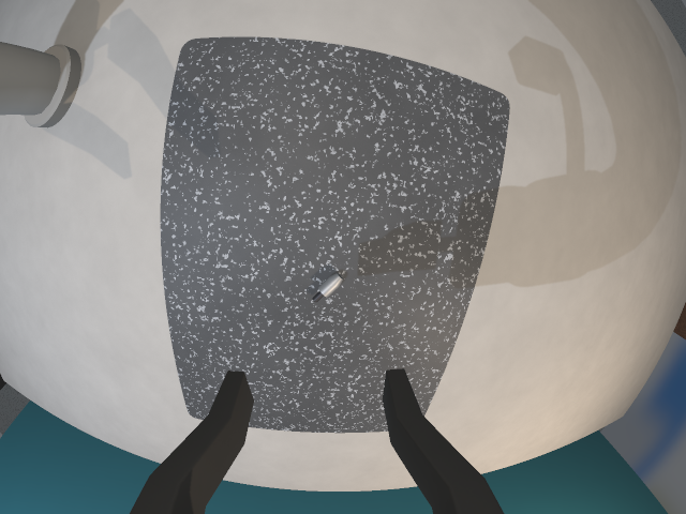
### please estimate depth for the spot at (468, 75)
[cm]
20 cm.

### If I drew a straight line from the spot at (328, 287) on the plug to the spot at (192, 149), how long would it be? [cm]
16.2 cm.

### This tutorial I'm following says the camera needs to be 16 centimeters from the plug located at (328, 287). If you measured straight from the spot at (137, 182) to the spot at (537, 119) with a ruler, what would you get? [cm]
38.7 cm.

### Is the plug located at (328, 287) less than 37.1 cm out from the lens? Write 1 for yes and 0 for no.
1

